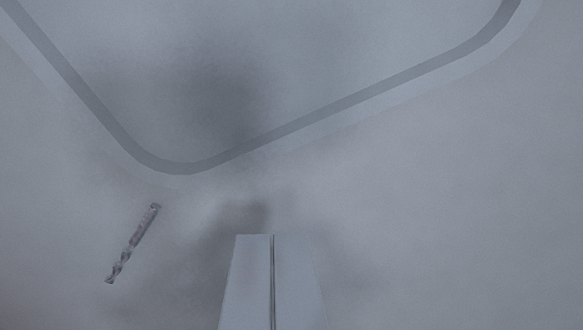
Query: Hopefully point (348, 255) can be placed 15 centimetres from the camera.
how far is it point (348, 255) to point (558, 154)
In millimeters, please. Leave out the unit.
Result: 101
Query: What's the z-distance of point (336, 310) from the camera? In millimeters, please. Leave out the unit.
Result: 213
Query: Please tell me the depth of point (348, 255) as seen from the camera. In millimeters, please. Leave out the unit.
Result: 188
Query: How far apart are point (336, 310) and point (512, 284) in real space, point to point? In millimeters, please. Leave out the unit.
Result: 97
